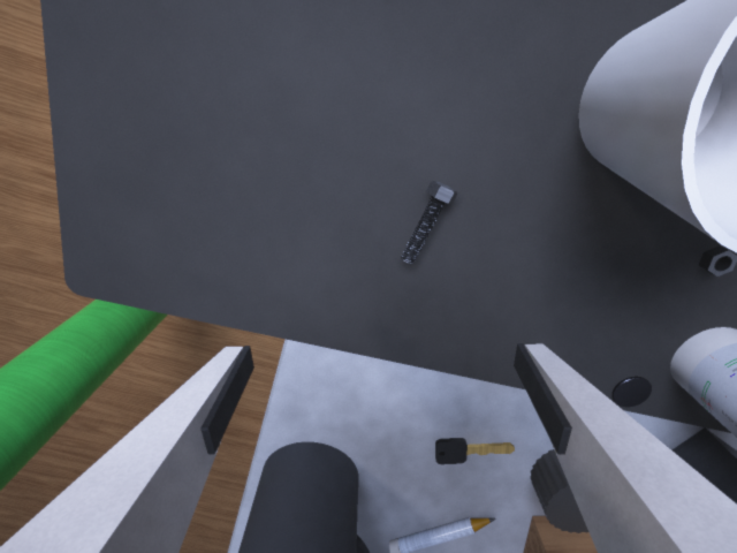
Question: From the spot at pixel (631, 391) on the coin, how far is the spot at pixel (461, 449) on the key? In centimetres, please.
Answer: 11.3

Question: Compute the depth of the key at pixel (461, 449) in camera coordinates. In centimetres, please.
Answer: 26.2

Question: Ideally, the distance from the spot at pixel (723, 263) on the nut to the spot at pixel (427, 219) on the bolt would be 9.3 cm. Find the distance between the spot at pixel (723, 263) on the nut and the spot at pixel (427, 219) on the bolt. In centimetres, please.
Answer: 16

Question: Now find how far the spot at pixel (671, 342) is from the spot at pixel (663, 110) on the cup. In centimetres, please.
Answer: 17.4

